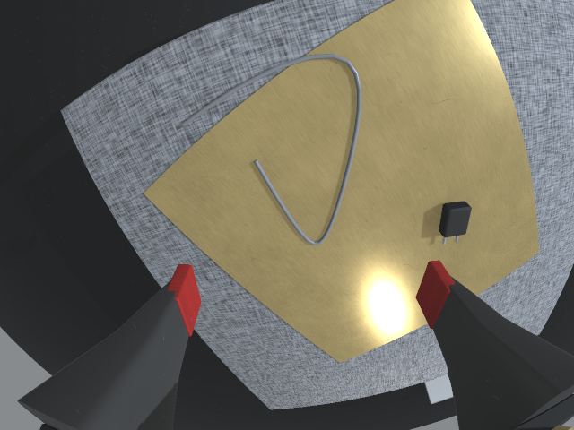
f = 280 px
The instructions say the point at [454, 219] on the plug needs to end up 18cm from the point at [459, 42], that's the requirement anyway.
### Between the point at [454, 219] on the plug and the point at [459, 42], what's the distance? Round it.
approximately 20cm

